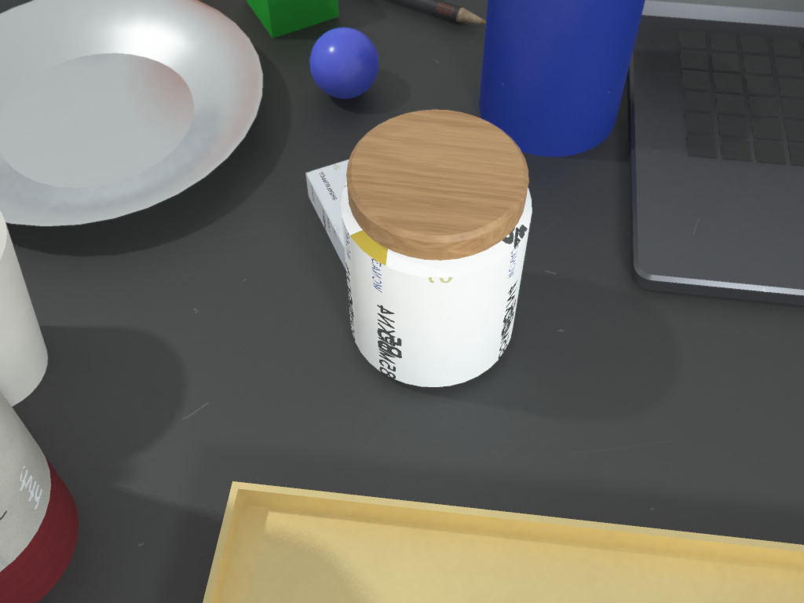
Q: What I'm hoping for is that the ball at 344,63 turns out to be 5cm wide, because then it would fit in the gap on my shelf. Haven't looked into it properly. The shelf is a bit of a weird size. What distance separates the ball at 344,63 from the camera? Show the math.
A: Actual size ≈ 4.0 cm
Edges: (319, 38), (368, 87)
Apparent size = √((368 - 319)² + (87 - 38)²) = 69 px
Focal length ≈ 930 px
Depth = focal length · actual size / apparent size = 930 · 4.0 / 69 = 53.9 cm
